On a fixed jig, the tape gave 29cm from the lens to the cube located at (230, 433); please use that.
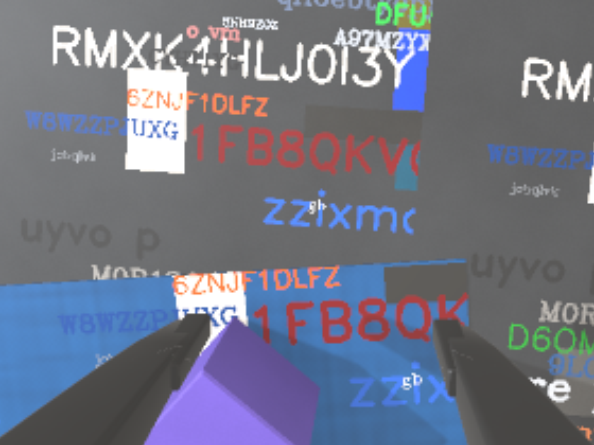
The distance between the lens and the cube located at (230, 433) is 29cm.
